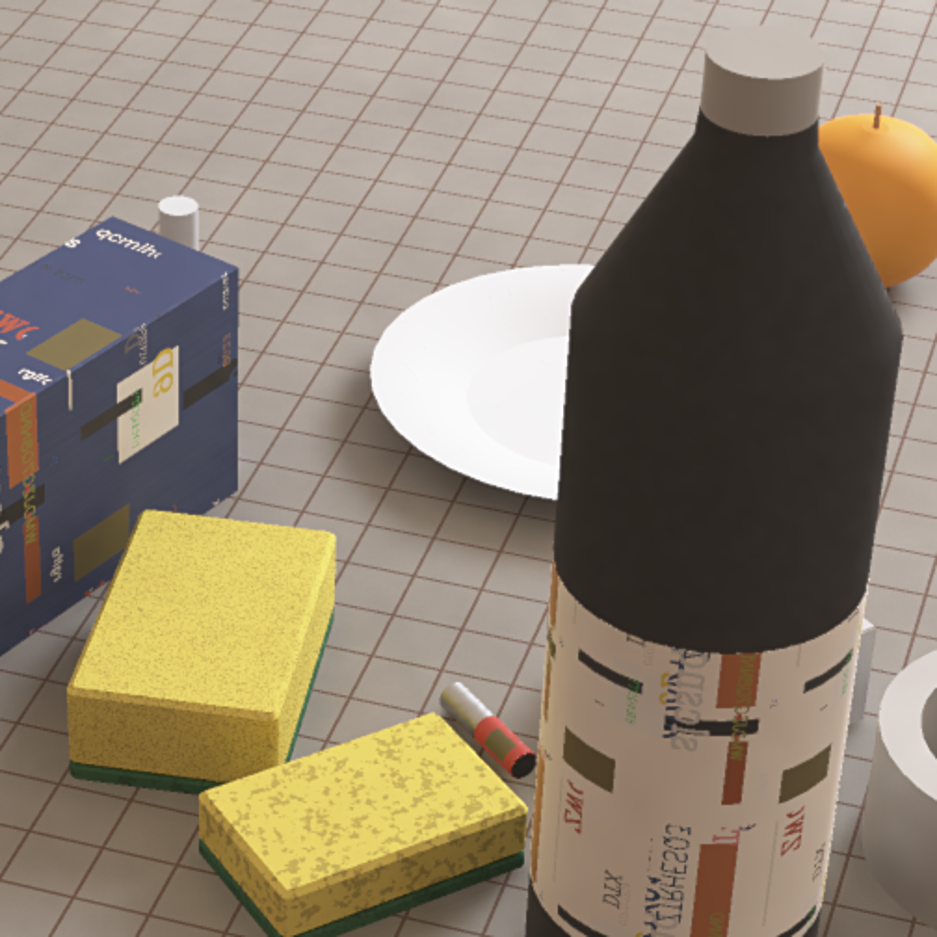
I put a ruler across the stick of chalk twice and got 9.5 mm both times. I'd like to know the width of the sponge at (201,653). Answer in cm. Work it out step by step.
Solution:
Depth ≈ 106.3 cm
Opposite edges: (88, 640), (317, 670)
Span in pixels = sqrt((317 - 88)^2 + (670 - 640)^2) = 231 px
Focal length ≈ 3200 px
Actual span = depth * span in pixels / focal length = 106.3 * 231 / 3200 = 7.7 cm
